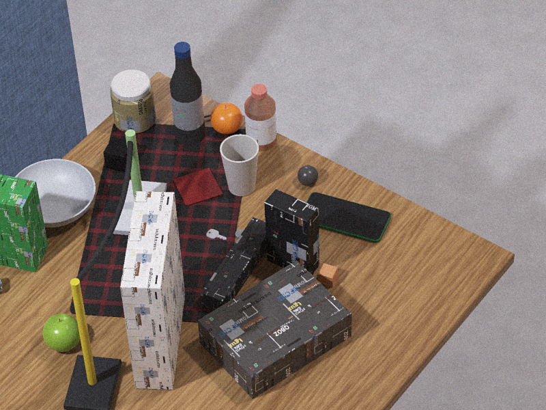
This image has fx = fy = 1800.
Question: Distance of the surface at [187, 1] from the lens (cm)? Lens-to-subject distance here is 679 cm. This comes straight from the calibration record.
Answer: 679 cm

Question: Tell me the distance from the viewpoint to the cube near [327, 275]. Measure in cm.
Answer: 435 cm

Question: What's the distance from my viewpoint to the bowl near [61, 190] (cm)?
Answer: 461 cm

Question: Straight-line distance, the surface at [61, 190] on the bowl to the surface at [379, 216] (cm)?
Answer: 81 cm

